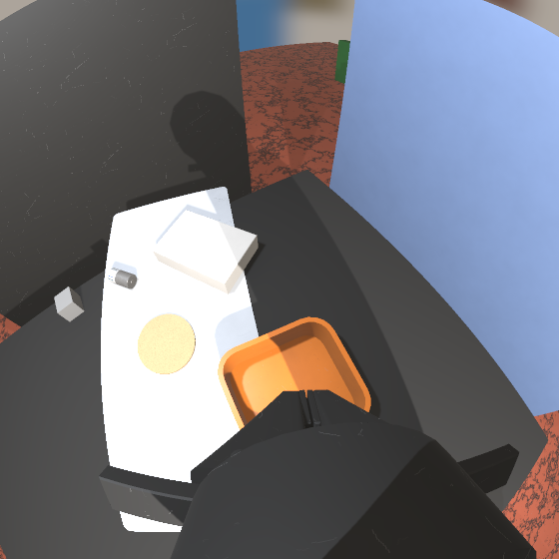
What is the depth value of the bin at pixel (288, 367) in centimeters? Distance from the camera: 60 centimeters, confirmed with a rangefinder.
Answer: 60
